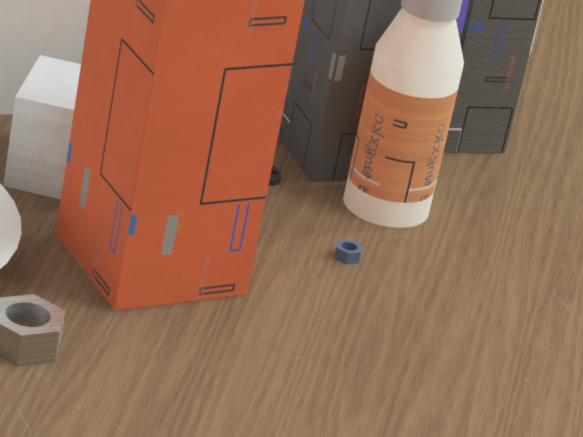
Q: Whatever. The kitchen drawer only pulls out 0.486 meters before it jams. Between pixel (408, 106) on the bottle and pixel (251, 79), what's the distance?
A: 0.143 meters.
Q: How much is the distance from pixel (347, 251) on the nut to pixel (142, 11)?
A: 0.198 meters.
